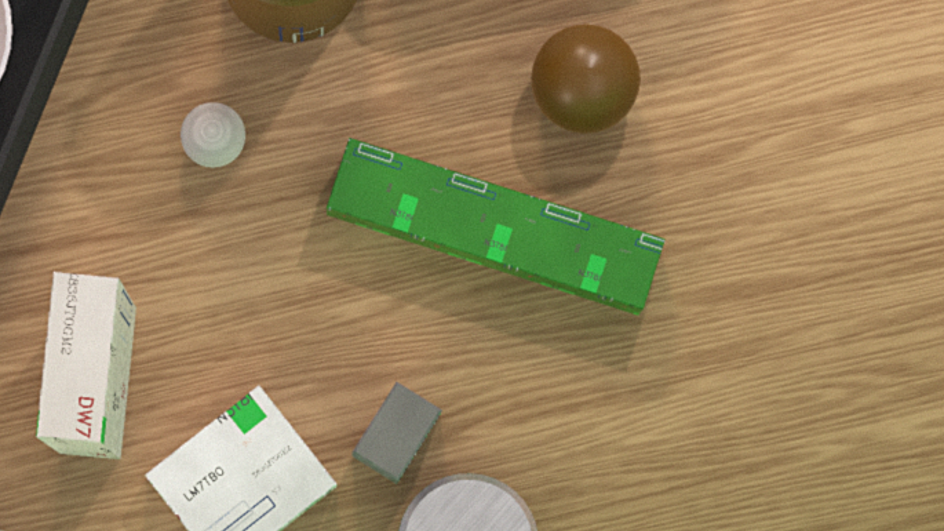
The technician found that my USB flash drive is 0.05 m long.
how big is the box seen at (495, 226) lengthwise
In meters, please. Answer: 0.2 m
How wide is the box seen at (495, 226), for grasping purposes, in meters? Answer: 0.05 m
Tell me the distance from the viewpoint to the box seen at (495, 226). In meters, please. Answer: 2.14 m
